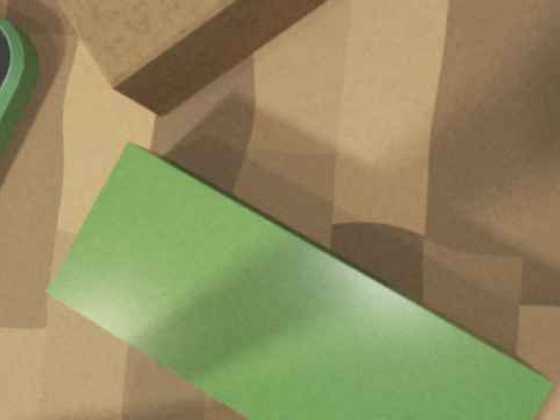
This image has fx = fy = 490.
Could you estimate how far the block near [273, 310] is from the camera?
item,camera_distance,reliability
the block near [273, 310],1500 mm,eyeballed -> 84 mm
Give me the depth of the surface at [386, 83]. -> 100 mm
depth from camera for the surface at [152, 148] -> 107 mm
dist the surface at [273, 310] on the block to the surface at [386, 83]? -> 51 mm
